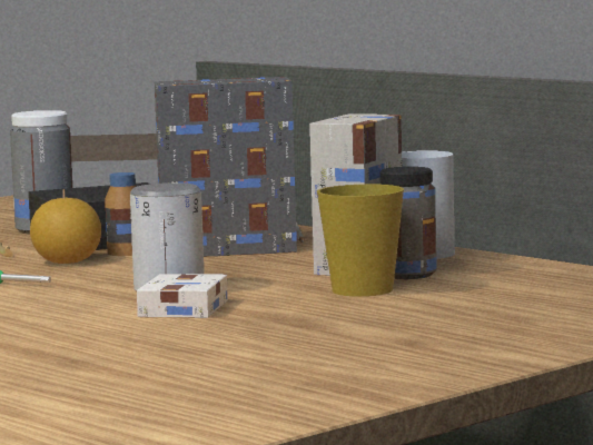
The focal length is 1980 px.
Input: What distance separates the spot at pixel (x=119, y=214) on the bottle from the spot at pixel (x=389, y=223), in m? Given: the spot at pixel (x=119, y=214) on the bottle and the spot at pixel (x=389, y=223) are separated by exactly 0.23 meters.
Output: 0.23 meters
